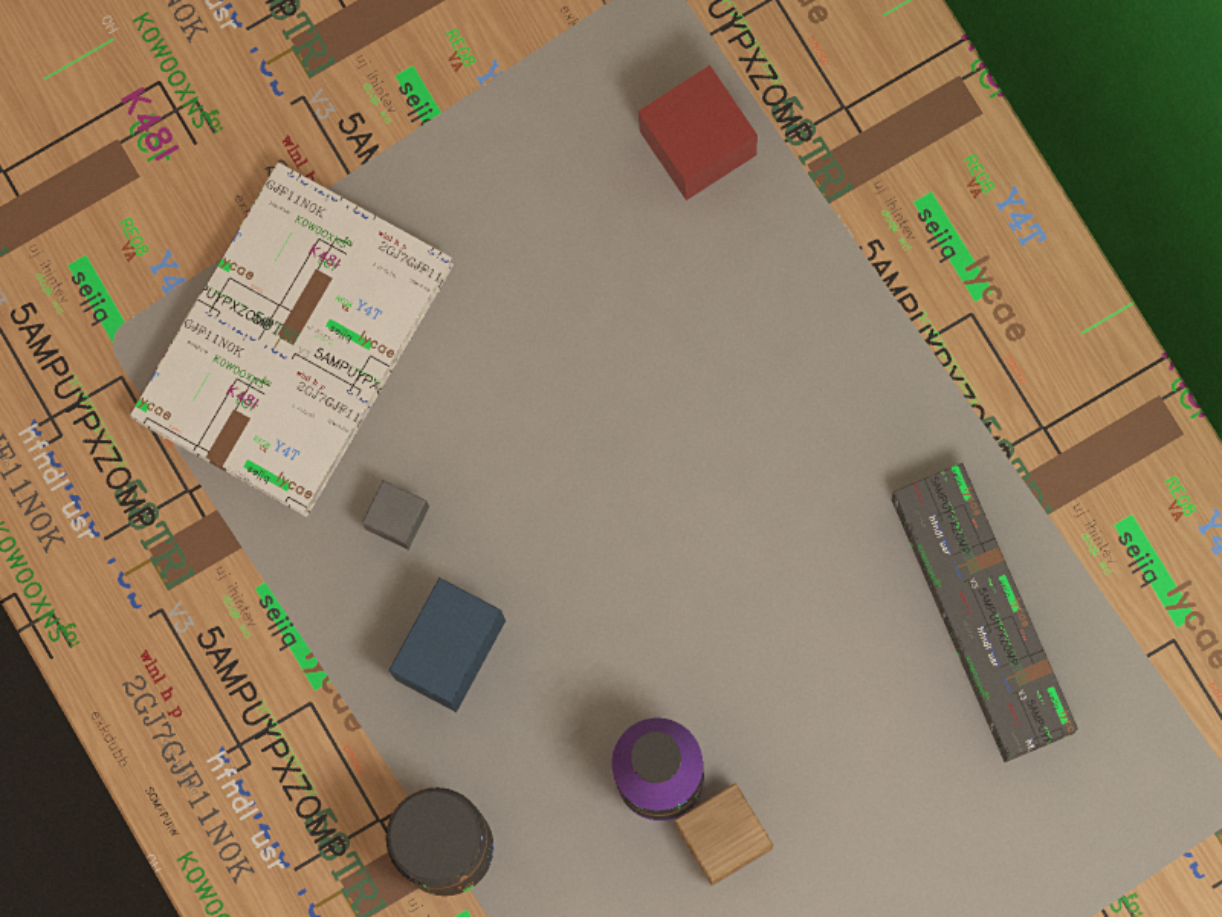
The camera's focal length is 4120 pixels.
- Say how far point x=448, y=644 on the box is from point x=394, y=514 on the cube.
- About 0.1 m apart.
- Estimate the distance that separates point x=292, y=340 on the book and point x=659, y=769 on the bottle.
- Close to 0.39 m.
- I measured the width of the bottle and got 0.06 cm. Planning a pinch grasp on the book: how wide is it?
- About 0.13 m.
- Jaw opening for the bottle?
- It looks closer to 0.06 m, so I'd double-check that 0.06 cm.
